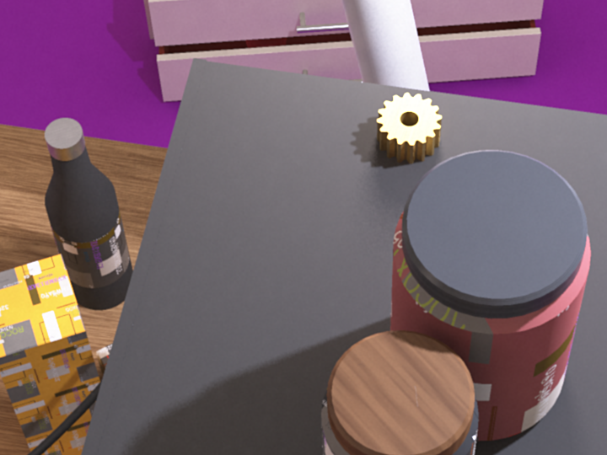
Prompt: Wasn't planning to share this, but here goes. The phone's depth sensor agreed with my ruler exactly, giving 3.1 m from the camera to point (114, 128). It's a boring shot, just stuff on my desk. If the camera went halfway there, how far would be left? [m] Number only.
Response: 1.55

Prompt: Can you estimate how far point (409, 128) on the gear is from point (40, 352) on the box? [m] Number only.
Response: 0.58

